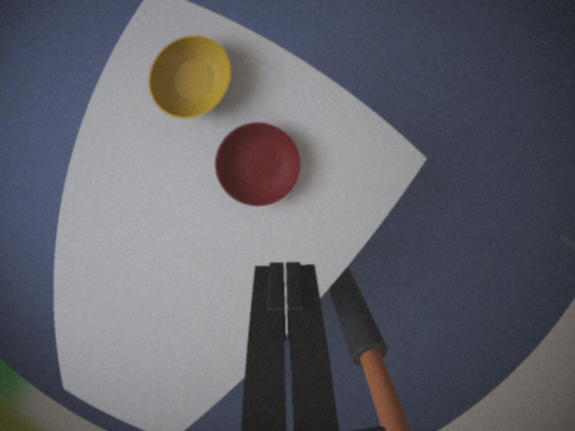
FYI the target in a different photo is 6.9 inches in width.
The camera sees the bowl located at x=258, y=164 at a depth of 14.2 inches.
